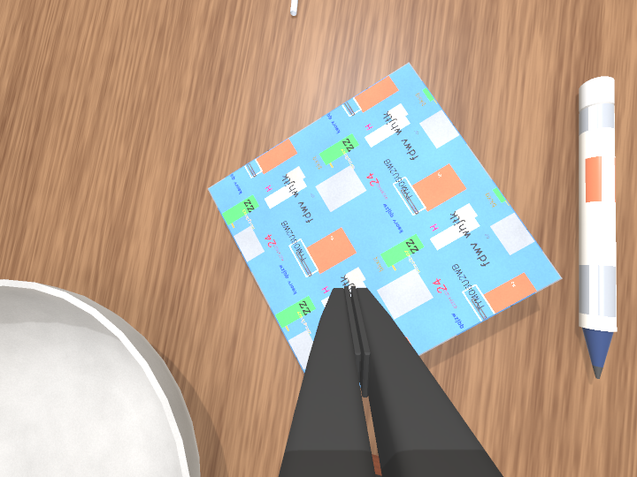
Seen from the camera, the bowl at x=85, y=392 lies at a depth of 7 inches.
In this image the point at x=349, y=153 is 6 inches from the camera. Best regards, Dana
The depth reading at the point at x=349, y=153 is 6 inches.
